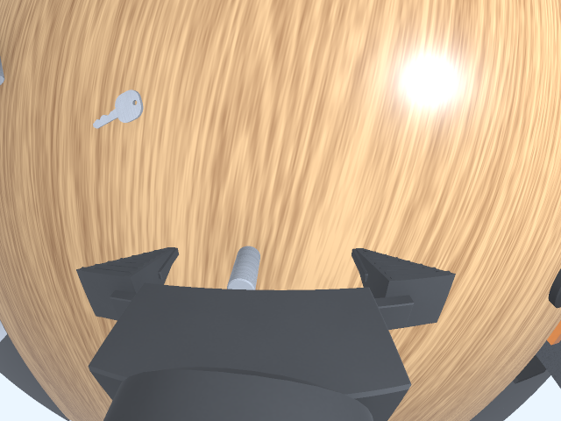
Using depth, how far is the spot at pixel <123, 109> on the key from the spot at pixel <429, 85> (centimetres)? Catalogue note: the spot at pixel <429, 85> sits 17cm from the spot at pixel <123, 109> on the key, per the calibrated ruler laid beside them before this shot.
I get 17cm.
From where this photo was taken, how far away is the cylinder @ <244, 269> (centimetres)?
13cm.
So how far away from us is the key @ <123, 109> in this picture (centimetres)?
Depth: 12cm.
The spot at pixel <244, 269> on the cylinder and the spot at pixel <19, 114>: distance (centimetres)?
It comes to 21cm.
